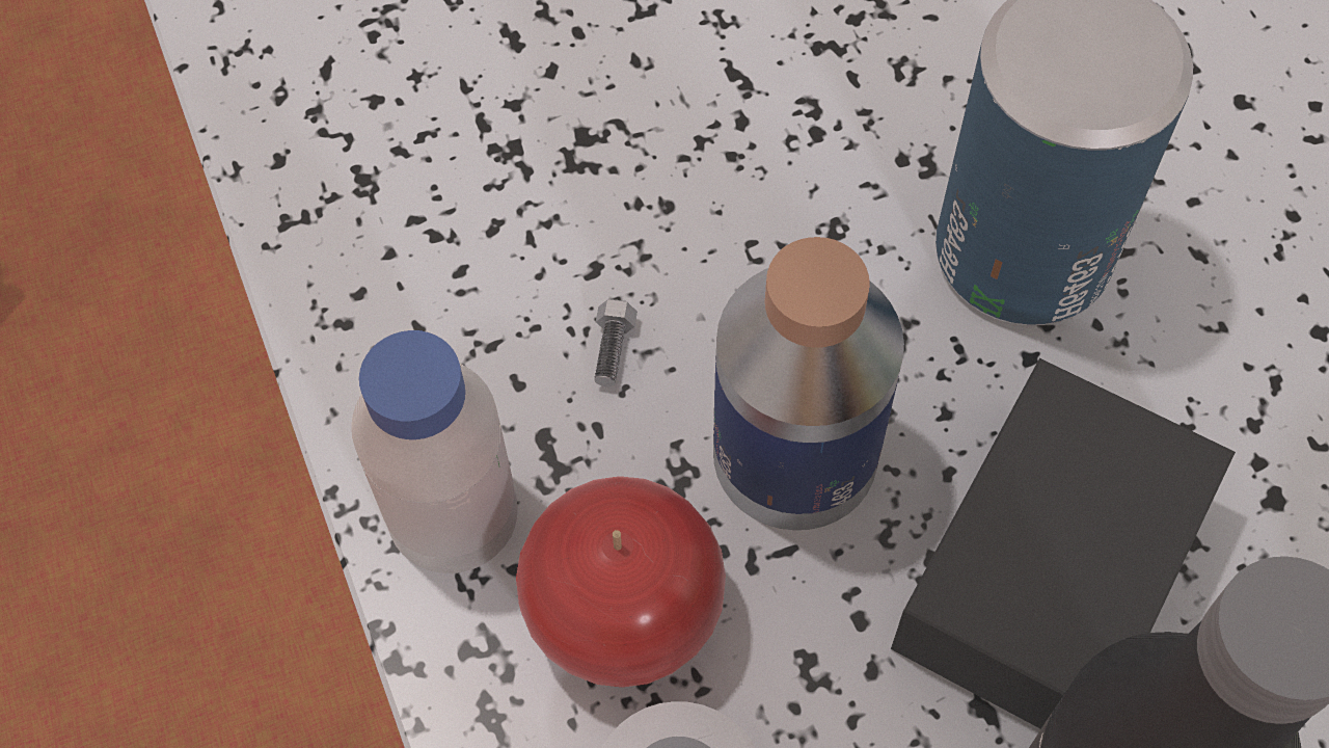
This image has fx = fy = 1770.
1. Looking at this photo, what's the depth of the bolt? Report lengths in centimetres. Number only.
63.7
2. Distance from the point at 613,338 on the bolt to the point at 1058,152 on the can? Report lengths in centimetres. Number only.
17.5
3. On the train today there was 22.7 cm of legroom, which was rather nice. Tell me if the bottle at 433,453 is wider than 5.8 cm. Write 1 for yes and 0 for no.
0
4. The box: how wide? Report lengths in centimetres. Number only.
7
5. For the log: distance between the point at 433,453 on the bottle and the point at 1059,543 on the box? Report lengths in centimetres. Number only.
20.1
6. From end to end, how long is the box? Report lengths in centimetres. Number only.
10.9
